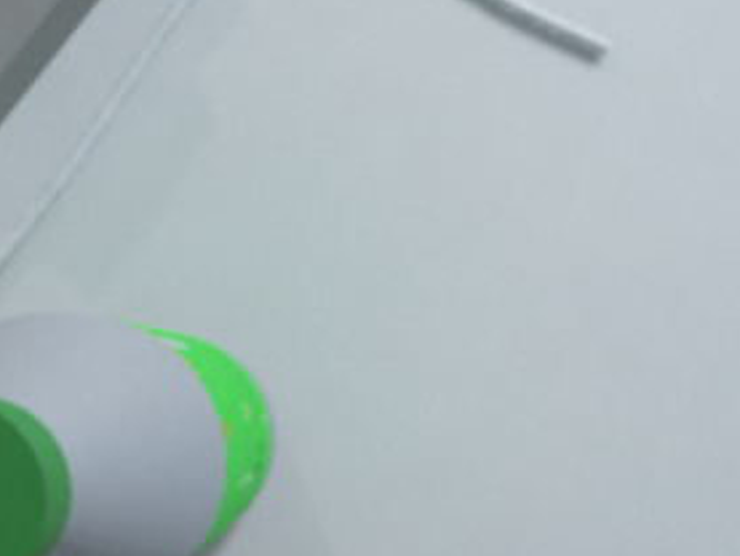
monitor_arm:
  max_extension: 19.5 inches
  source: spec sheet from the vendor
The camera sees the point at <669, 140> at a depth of 13.2 inches.
